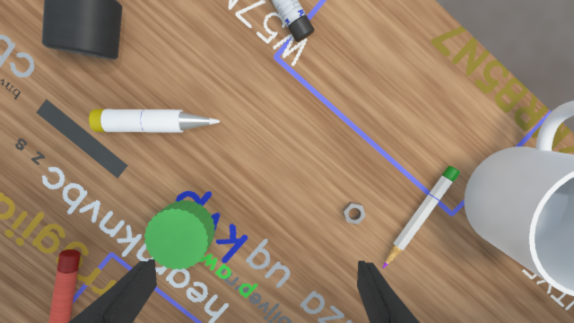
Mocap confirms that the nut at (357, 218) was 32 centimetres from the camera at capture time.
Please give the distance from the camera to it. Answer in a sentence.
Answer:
That's given as 32 centimetres.
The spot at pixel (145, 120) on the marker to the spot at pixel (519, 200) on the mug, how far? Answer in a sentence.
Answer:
It comes to 28.7 centimetres.
